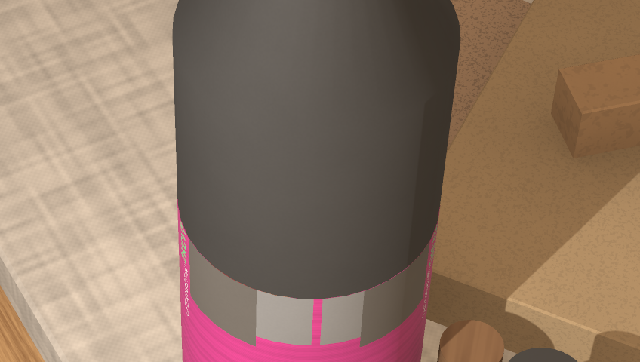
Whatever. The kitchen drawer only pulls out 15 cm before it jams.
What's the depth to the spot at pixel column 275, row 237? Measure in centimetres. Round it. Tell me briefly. It's roughly 59 cm from the lens.
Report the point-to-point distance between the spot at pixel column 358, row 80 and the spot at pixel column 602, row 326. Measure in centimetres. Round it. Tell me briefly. About 20 cm, straight-line.
